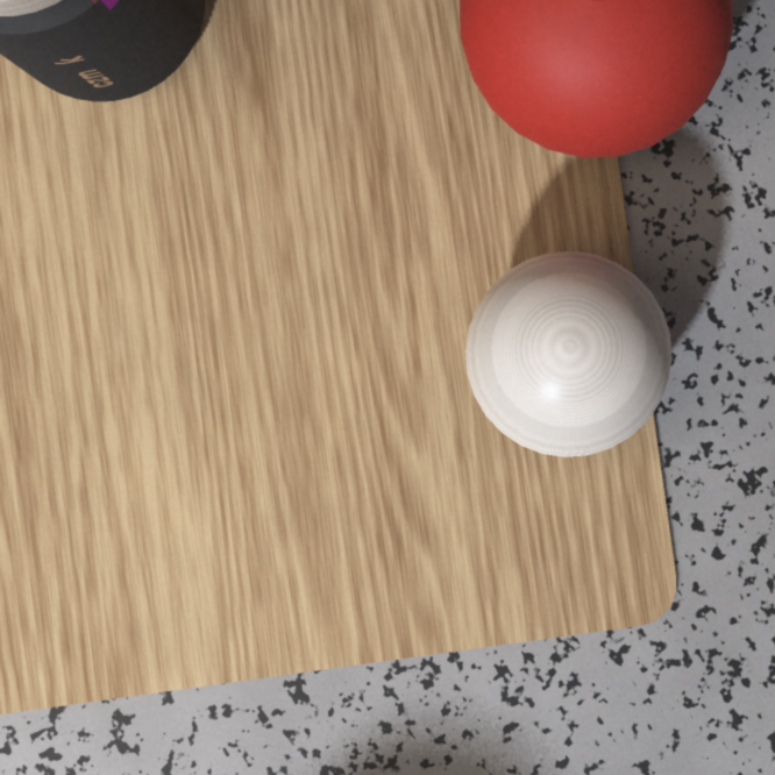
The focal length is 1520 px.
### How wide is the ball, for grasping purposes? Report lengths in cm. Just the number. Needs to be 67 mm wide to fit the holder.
5.5

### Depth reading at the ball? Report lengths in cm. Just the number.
39.1

